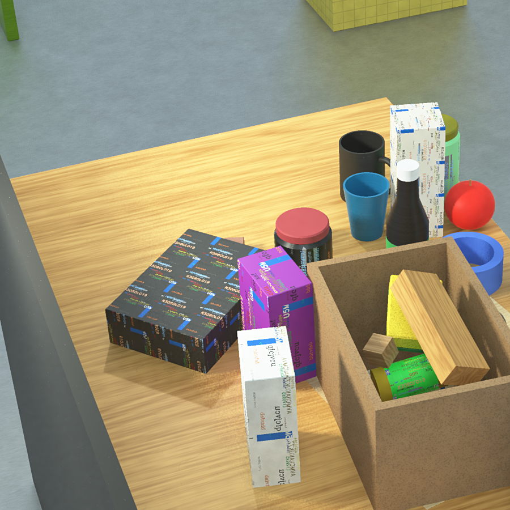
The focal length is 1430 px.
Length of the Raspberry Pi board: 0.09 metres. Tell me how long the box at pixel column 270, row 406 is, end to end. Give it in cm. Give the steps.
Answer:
Depth ≈ 175.1 cm
Endpoints: (264, 328), (277, 484)
Size in the image = √((277 − 264)² + (484 − 328)²) = 157 px
Actual size = depth × size in the image / focal length = 175.1 × 157 / 1430 = 19.2 cm
